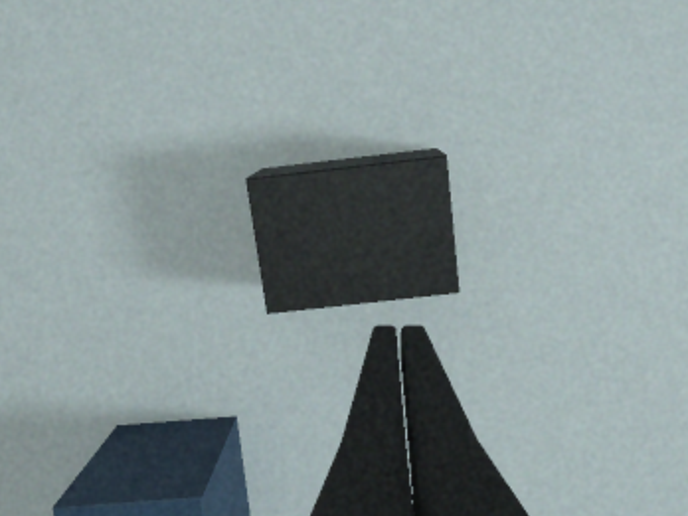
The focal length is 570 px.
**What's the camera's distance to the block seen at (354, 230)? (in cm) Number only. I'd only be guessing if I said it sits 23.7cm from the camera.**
19.2

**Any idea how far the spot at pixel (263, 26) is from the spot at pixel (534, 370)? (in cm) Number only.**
17.3

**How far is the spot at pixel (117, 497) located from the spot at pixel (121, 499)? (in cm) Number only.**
0.2

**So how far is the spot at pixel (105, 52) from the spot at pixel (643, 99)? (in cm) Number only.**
20.2

